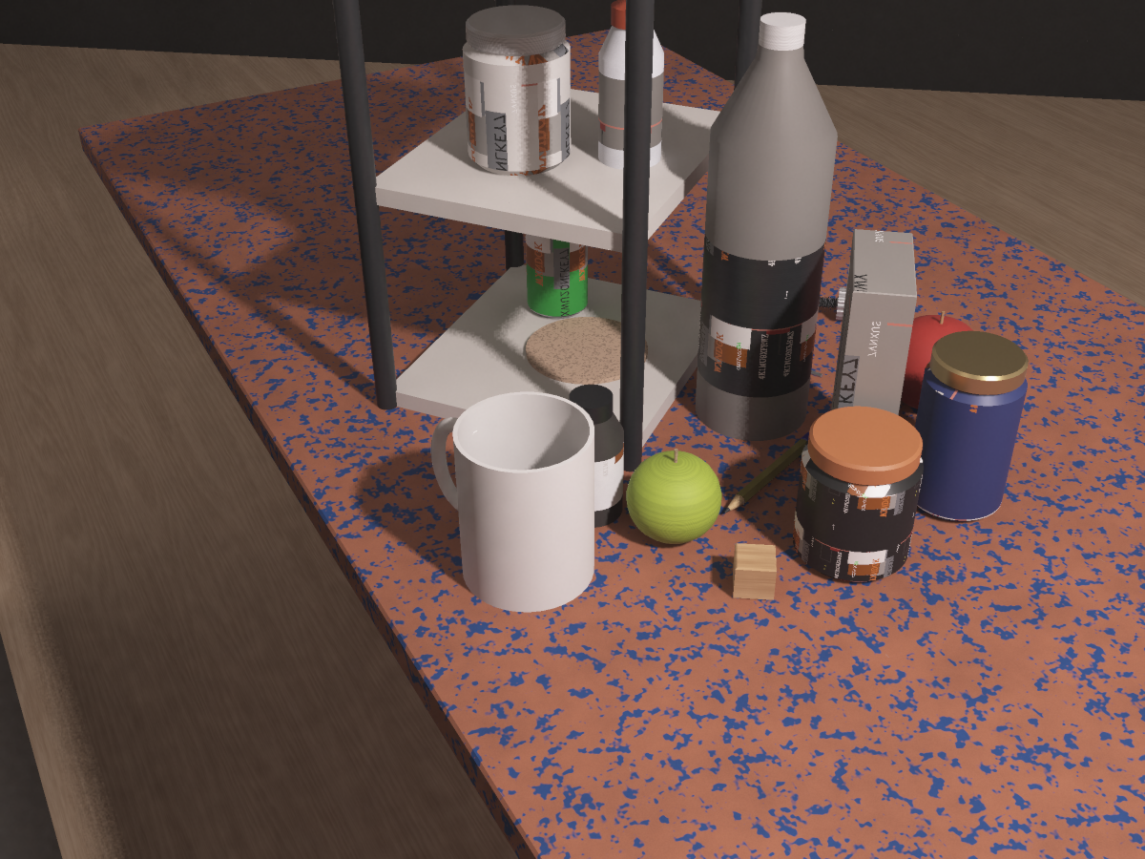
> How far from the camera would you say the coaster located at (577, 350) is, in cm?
Somewhere near 109.5 cm.
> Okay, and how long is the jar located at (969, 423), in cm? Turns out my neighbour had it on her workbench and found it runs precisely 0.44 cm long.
That 0.44 cm doesn't fit this picture. I'd estimate 13.3 cm.
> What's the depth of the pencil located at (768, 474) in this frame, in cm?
Approximately 96.6 cm.
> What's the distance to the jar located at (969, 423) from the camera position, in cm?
That's 88 cm.
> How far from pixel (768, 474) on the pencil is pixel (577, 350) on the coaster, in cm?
About 21.3 cm.
